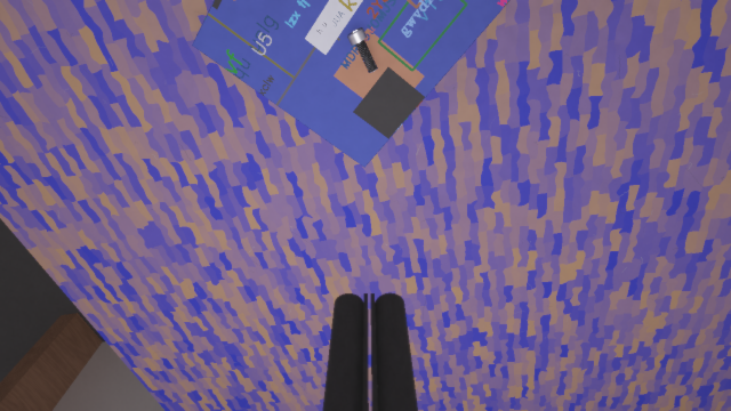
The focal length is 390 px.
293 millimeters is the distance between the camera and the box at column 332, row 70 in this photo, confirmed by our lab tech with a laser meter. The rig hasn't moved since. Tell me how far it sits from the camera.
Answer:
293 millimeters
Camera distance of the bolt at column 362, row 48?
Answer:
approx. 275 millimeters
